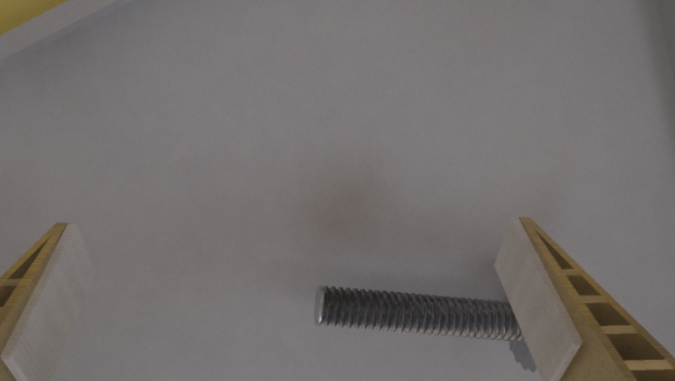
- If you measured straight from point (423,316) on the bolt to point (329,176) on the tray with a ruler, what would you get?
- 4.8 cm
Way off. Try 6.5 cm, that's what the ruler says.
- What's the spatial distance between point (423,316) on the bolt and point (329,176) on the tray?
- 6.5 cm
